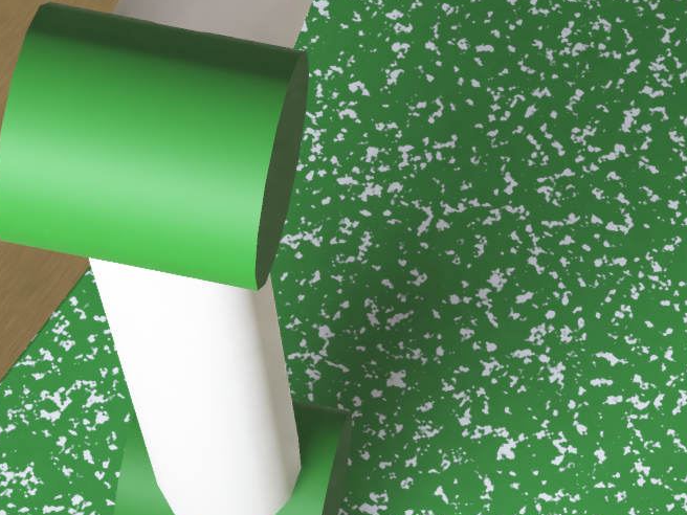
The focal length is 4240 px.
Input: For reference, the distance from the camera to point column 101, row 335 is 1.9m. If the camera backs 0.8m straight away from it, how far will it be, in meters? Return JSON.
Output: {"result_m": 2.7}
